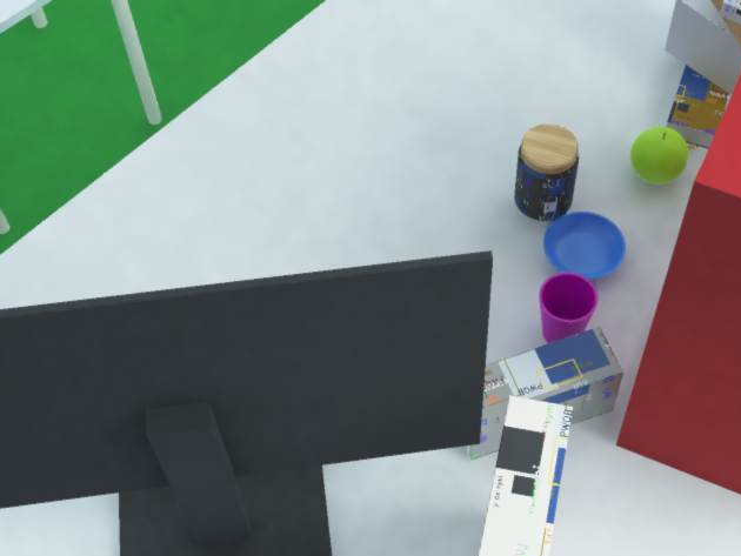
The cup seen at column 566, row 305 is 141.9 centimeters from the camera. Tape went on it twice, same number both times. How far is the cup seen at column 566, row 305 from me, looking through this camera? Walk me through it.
Distance from the camera = 141.9 cm (from the question)
There's nothing to calculate: the depth is 141.9 cm.
